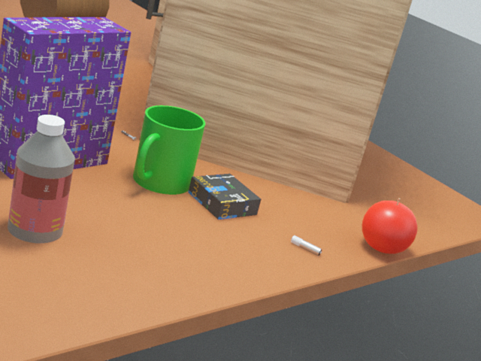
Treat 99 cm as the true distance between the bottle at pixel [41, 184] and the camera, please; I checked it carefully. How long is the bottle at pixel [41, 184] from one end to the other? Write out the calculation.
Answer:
Depth ≈ 99.0 cm (from the question)
Endpoints: (32, 242), (52, 116)
Size in pixels = √((52 - 32)² + (242 - 116)²) = 128 px
Focal length ≈ 830 px
True size = depth × size in pixels / focal length = 99.0 × 128 / 830 = 15.3 cm
